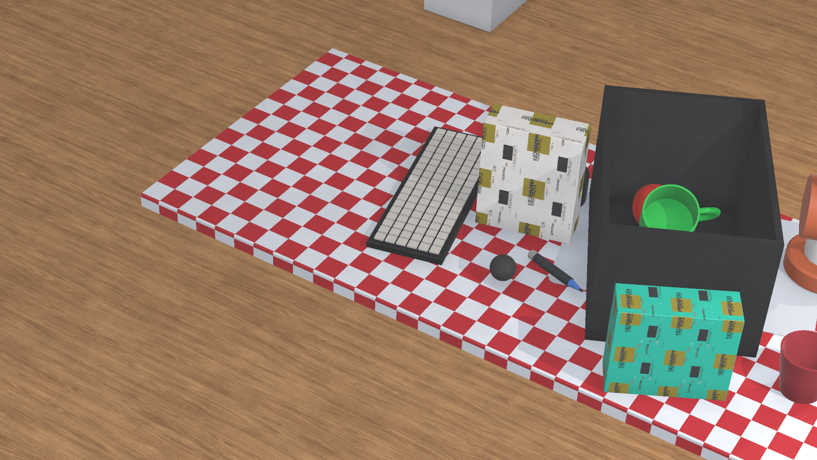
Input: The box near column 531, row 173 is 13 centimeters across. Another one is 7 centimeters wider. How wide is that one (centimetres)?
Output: 20 centimeters
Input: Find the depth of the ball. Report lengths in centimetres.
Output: 178 centimeters
